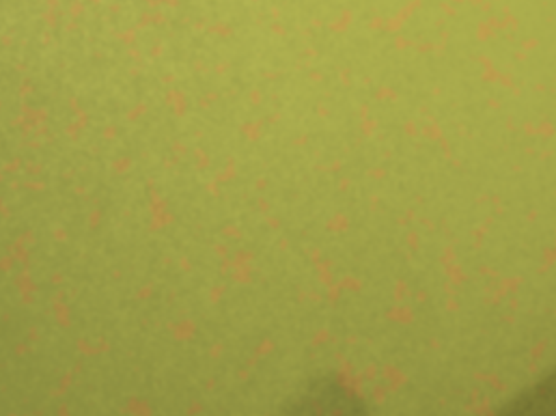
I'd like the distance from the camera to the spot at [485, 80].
172 mm

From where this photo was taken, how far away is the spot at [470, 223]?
161 mm

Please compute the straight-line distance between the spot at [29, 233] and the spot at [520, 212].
110 mm

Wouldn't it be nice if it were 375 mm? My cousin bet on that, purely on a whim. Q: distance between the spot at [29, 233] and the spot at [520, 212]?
110 mm

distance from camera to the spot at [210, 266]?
157 mm

